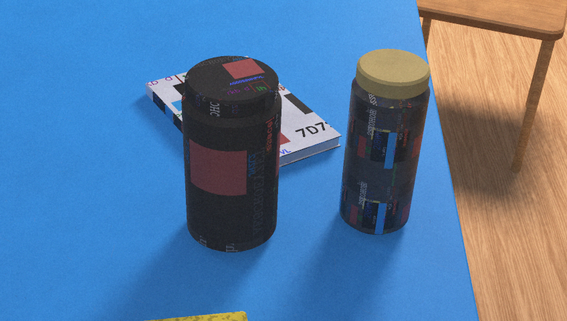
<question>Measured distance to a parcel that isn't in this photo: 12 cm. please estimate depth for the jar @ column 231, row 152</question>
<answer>58 cm</answer>
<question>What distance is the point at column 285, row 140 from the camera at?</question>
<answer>75.9 cm</answer>
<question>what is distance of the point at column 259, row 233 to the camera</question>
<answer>63.7 cm</answer>
